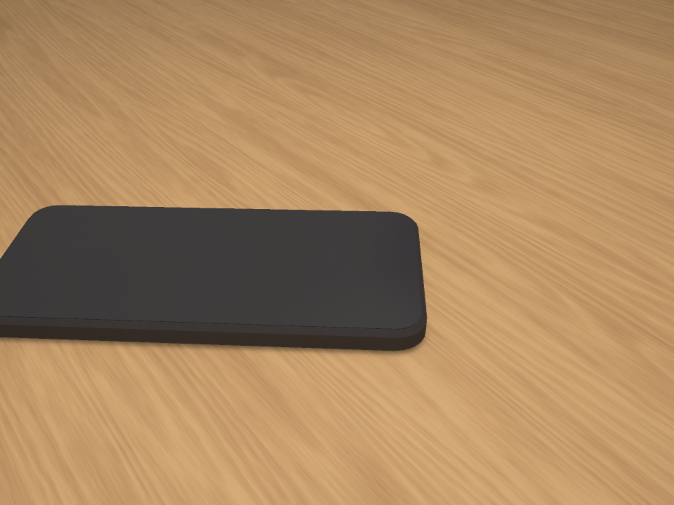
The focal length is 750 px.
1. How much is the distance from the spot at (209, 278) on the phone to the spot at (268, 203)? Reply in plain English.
Estimated: 63mm.
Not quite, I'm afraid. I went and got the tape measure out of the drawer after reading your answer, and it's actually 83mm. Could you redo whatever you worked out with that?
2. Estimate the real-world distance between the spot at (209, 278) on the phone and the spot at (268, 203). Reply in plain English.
From what you told me, 83mm.
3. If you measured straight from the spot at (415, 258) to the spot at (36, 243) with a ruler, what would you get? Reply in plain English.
172mm
